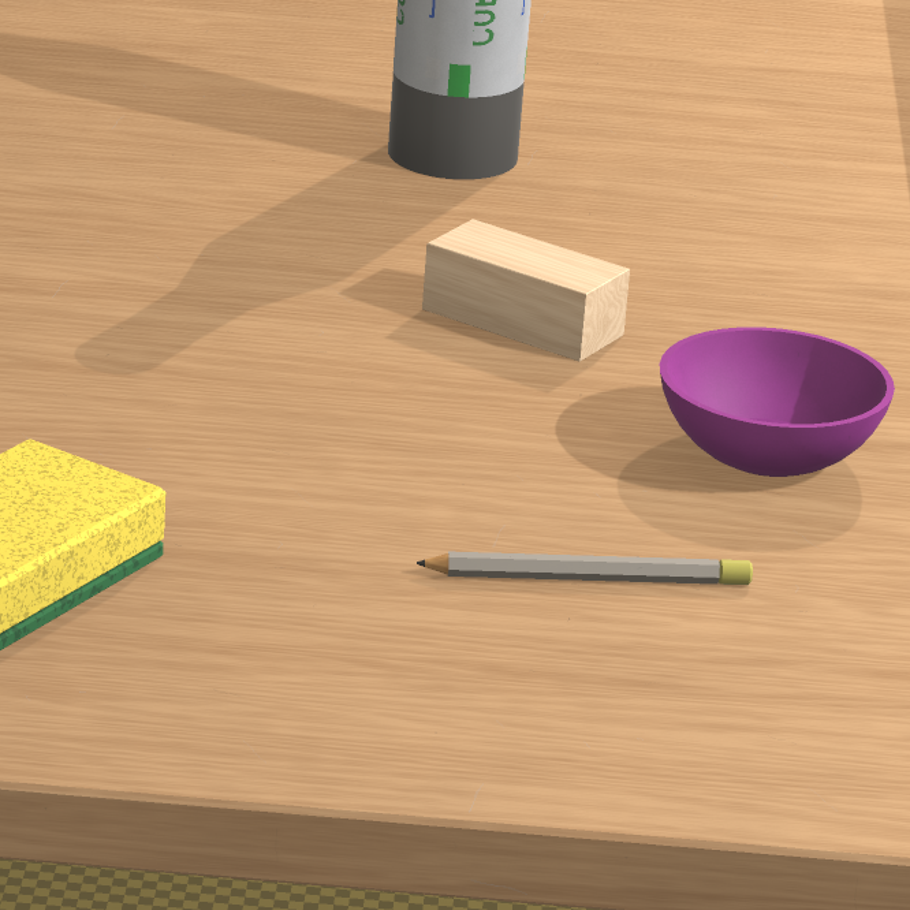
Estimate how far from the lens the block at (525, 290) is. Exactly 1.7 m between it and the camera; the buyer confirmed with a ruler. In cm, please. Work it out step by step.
Distance from the camera = 170.0 cm, as given
No estimate is needed, so the answer is 170.0 cm.
